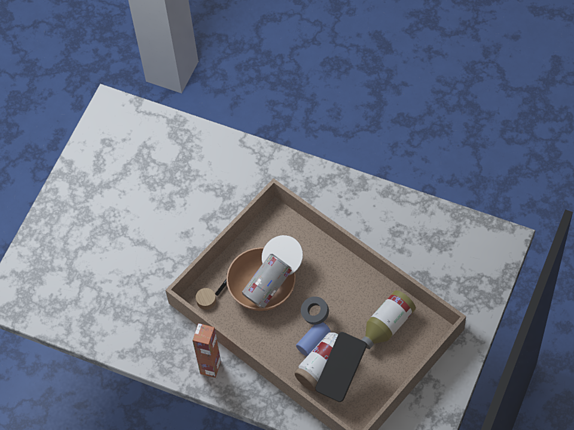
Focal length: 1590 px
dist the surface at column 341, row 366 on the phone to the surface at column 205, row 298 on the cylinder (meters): 0.39
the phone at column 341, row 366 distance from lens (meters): 3.68
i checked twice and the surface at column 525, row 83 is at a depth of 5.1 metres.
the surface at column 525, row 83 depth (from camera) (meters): 5.1
